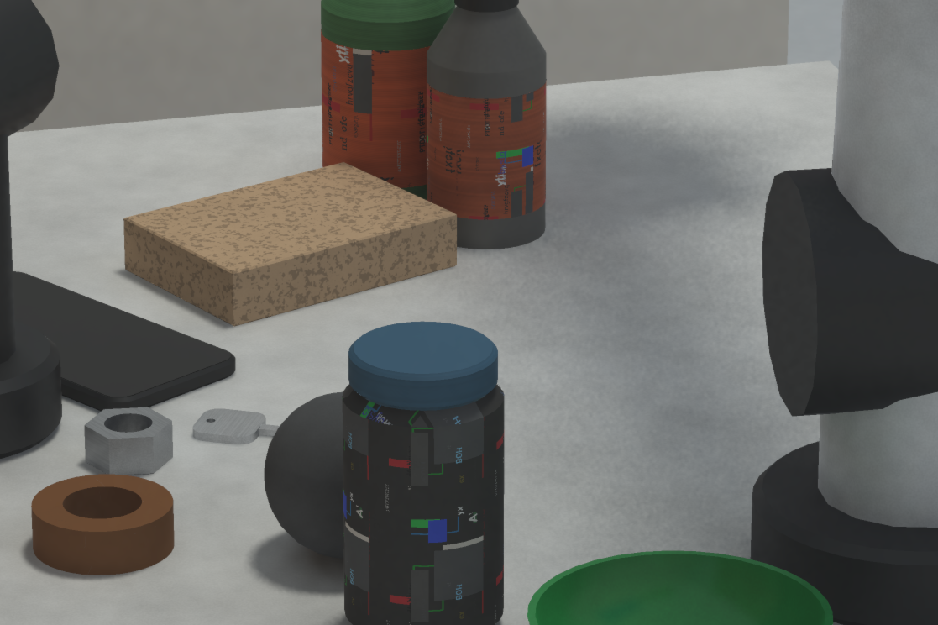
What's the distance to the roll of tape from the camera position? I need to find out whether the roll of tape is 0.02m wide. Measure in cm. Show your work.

True span ≈ 5.6 cm
Edges: (32, 526), (173, 523)
Span in pixels = √((173 - 32)² + (526 - 523)²) = 141 px
Focal length ≈ 4720 px
Depth = focal length · true span / span in pixels = 4720 · 5.6 / 141 = 187.5 cm
